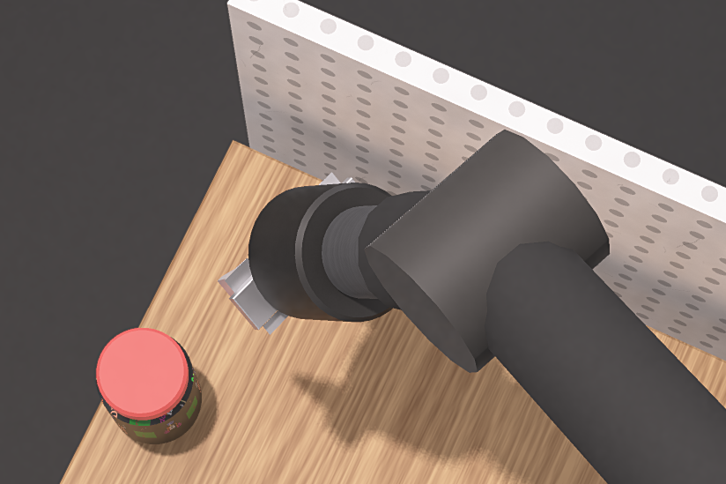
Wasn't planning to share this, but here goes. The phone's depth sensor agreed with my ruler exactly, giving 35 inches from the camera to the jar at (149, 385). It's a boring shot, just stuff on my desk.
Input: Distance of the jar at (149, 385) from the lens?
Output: It's 35 inches away.
